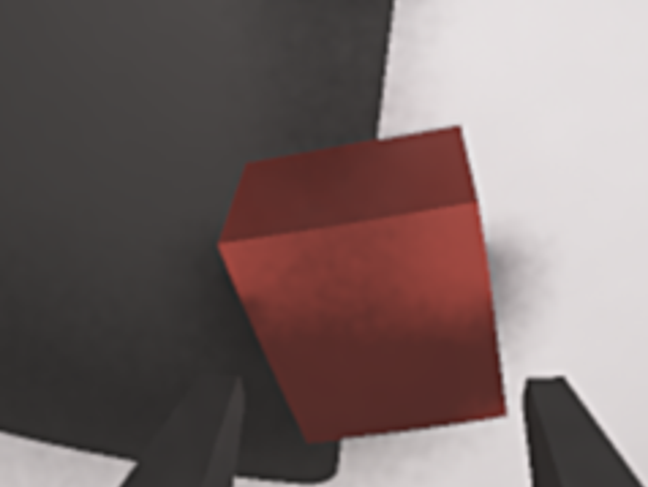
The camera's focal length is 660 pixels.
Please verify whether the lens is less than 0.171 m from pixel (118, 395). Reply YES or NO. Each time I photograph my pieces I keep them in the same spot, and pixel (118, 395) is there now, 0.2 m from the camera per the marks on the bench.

NO

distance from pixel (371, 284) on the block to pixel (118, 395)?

around 0.113 m

